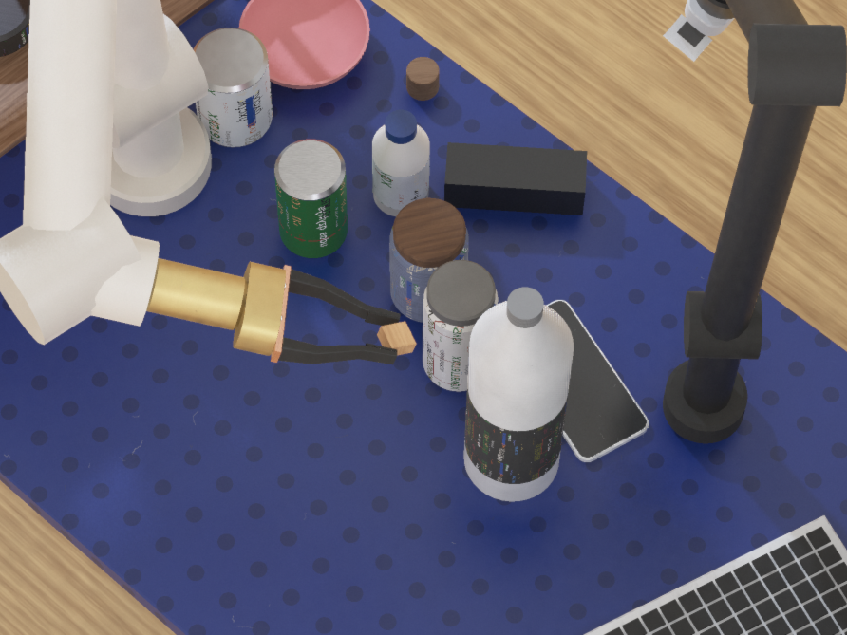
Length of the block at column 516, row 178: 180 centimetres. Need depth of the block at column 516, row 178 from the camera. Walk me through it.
180 centimetres can't be right, so I'll go by the picture.
Real span: about 13.3 cm
Edge pixels: (446, 174), (585, 183)
Apparent span = sqrt((585 - 446)^2 + (183 - 174)^2) = 139 px
Focal length: about 2660 px
Depth = focal length * real span / apparent span = 2660 * 13.3 / 139 = 254.5 cm
